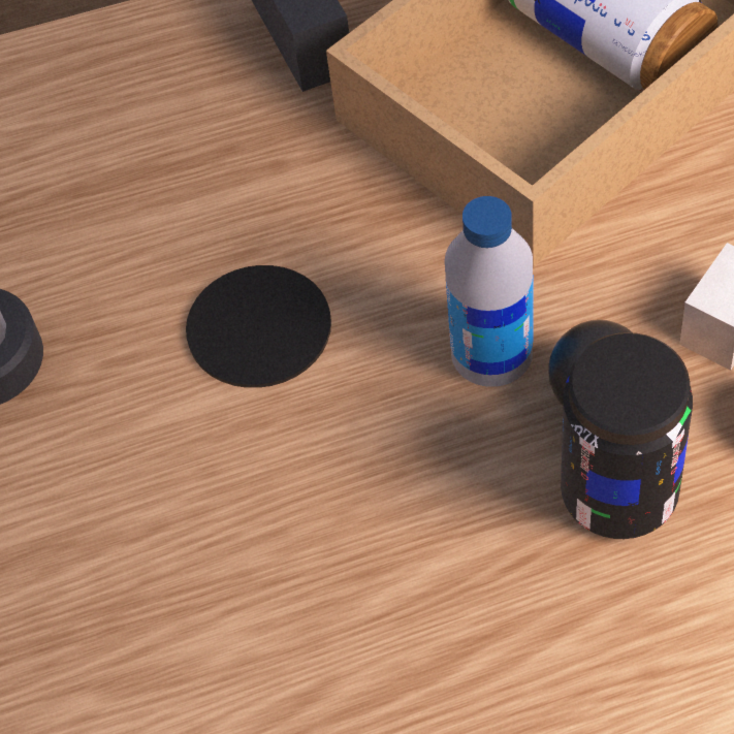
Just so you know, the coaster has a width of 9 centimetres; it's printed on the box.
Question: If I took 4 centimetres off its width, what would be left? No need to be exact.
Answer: 5 centimetres

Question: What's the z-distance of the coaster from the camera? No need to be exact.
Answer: 108 centimetres

